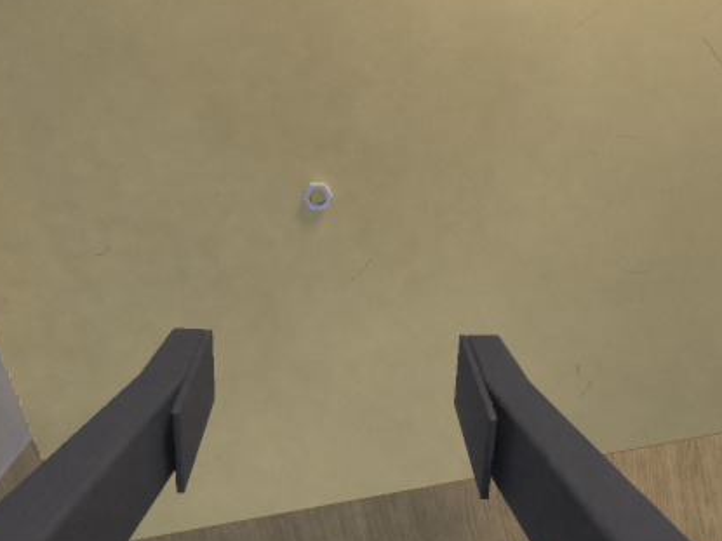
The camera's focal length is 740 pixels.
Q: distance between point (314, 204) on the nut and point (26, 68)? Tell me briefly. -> 4.7 inches or so.
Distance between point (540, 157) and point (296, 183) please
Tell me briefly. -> roughly 3.7 inches
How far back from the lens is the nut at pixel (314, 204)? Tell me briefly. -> Close to 11.3 inches.
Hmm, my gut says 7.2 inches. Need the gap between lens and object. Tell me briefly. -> 11.3 inches from the camera.
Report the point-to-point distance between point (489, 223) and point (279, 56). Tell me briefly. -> About 4 inches, straight-line.
